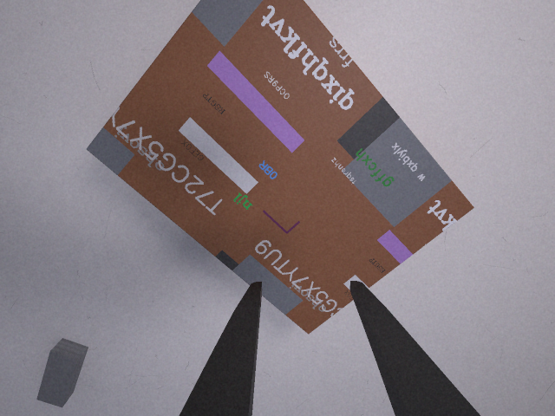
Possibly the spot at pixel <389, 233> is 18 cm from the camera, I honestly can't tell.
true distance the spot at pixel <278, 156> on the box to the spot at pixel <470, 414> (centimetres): 17
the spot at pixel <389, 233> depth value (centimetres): 23
